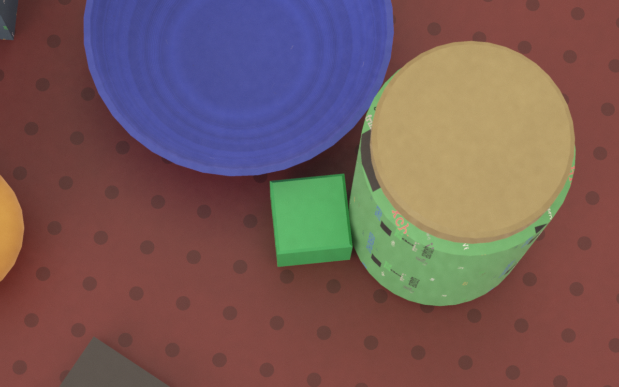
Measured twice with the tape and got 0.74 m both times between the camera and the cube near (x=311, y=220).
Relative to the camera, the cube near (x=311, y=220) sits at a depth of 0.74 m.
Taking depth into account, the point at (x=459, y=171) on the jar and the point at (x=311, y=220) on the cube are 0.132 m apart.
